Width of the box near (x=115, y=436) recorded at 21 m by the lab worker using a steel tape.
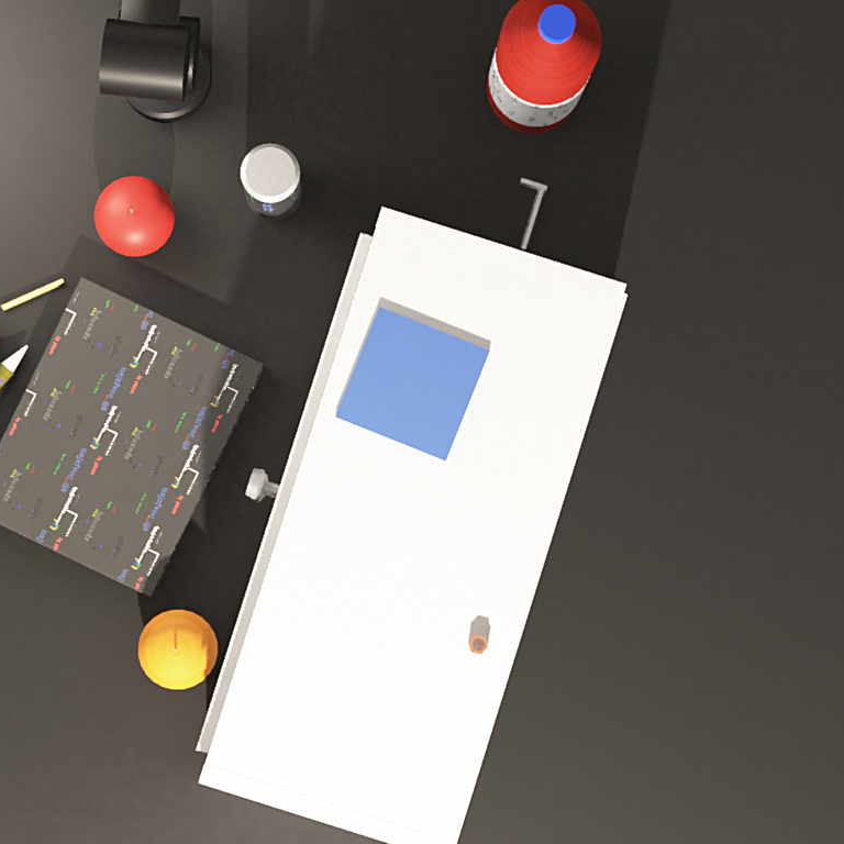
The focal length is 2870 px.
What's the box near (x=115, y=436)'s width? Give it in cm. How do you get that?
21 m can't be right, so I'll go by the picture.
Depth ≈ 266.9 cm
Edges: (25, 392), (206, 481)
Size in the image = √((206 - 25)² + (481 - 392)²) = 202 px
Physical size = depth × size in the image / focal length = 266.9 × 202 / 2870 = 18.8 cm
